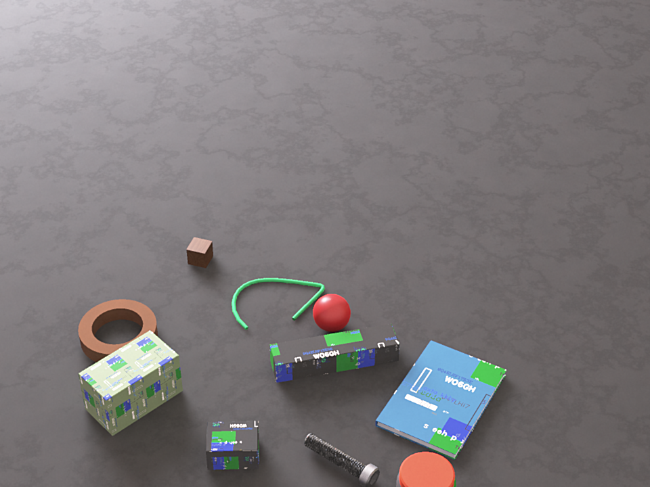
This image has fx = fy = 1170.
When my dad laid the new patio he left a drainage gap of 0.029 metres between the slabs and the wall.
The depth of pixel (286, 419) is 1.6 metres.
